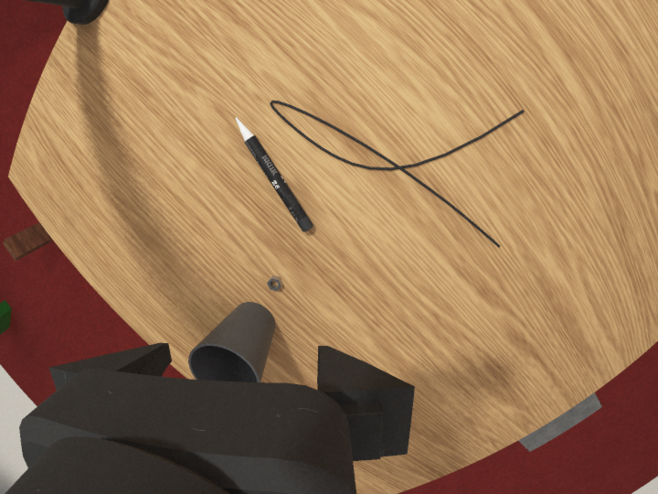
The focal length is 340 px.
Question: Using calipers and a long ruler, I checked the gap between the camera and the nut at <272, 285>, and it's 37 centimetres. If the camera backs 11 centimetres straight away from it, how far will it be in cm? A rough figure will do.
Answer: Going by the figure you gave, it's 48 centimetres.

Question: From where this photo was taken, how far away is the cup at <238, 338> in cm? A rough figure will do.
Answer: The depth is 31 centimetres.

